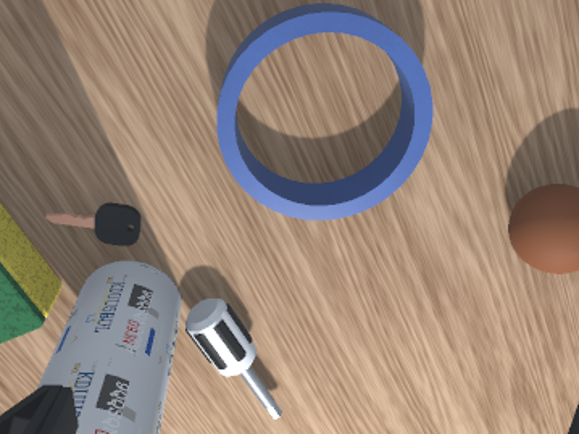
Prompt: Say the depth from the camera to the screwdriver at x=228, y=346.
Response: 29.1 cm

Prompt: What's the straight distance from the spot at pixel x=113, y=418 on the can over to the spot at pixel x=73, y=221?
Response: 11 cm

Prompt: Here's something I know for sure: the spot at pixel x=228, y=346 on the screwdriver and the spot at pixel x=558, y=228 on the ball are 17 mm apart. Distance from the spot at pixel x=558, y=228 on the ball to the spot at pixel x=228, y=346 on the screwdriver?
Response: That 17 mm doesn't fit this picture. I'd estimate 16.7 cm.

